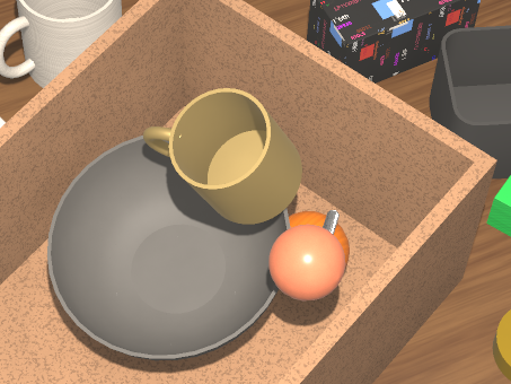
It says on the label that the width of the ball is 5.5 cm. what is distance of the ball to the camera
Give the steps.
Physical span = 5.5 cm (from the question)
Endpoints: (269, 262), (344, 262)
Span in pixels = 344 - 269 = 75 px
Focal length ≈ 1560 px
Distance = focal length × physical span / span in pixels = 1560 × 5.5 / 75 = 114.4 cm
